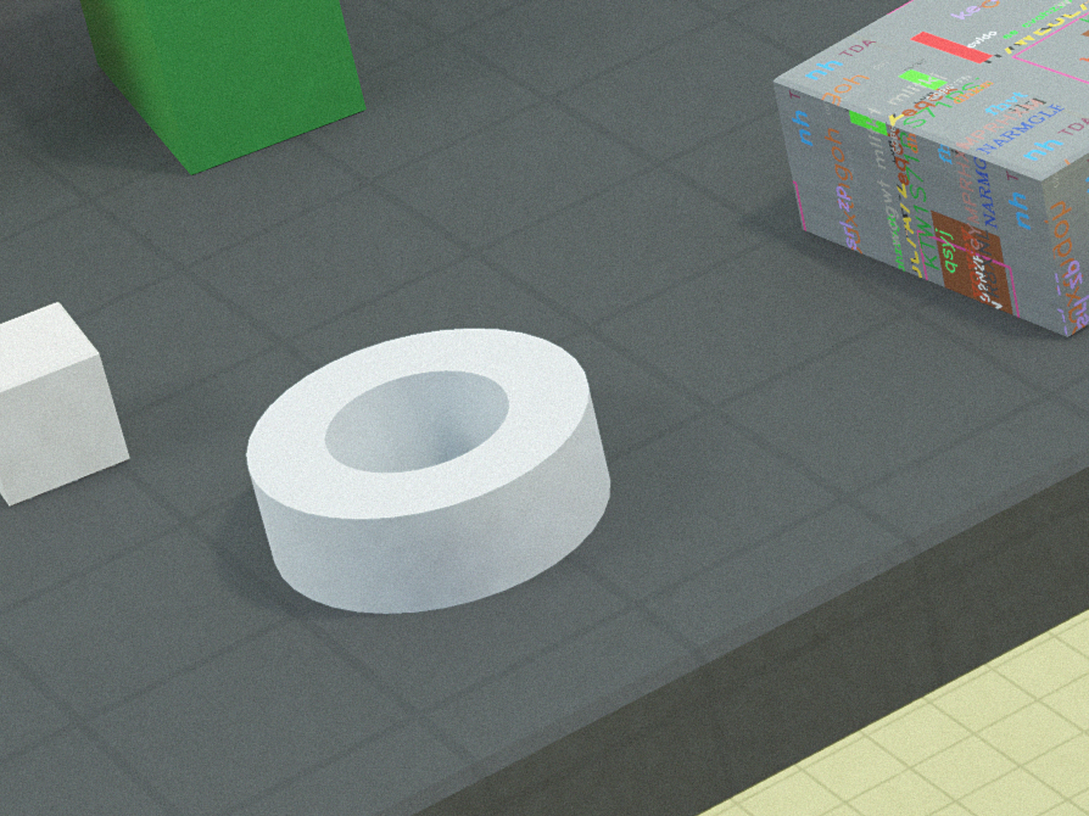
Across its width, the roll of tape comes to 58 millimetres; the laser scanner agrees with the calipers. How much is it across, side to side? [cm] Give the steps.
Physical size: about 5.8 cm (from the question)
No estimate is needed, so the answer is 5.8 cm.
